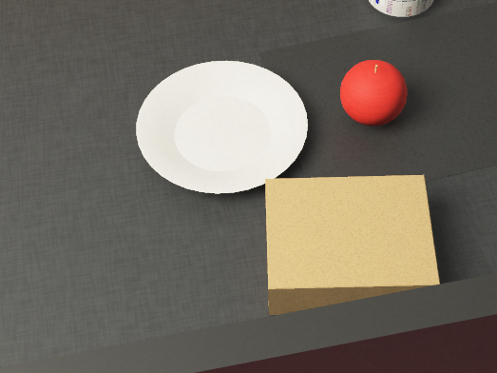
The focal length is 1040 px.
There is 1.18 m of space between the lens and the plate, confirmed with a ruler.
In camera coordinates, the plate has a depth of 1.18 m.
